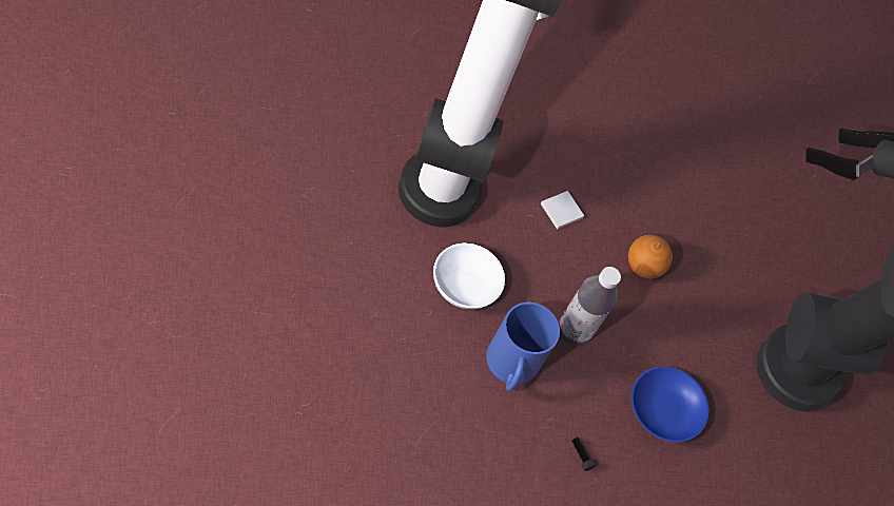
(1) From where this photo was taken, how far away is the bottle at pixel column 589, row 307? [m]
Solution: 2.14
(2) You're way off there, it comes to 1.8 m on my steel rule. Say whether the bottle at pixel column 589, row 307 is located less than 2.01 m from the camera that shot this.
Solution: yes
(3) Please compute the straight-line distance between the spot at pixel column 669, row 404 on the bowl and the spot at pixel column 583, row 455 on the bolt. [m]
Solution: 0.15
